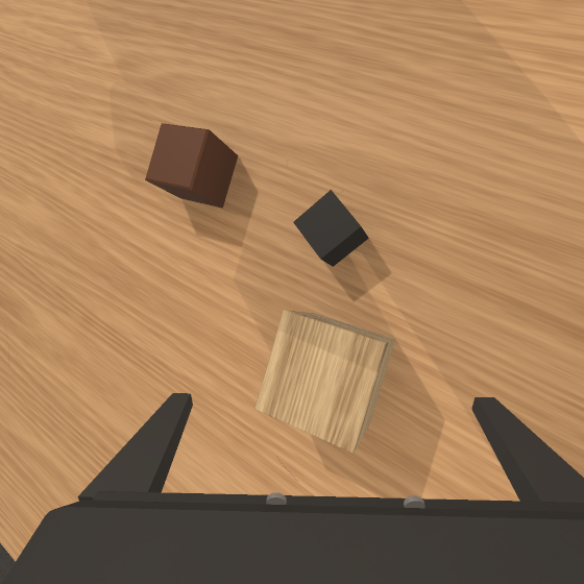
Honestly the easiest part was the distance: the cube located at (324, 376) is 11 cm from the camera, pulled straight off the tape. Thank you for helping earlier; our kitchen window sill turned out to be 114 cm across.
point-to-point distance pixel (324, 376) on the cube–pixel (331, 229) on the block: 5 cm
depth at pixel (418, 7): 14 cm
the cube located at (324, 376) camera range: 11 cm
